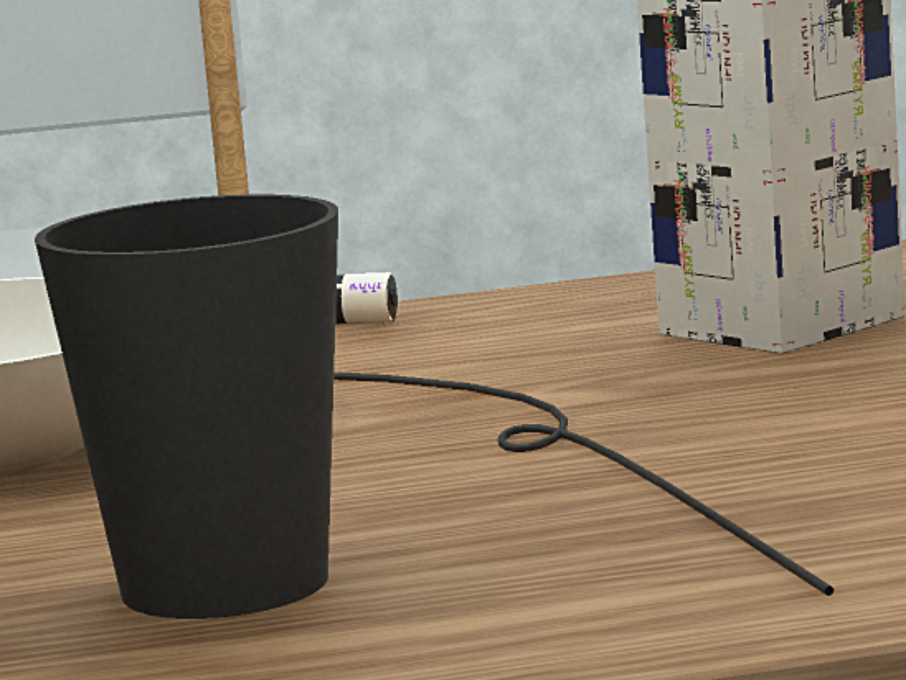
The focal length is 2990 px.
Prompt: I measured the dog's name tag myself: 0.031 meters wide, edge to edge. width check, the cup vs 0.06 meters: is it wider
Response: yes

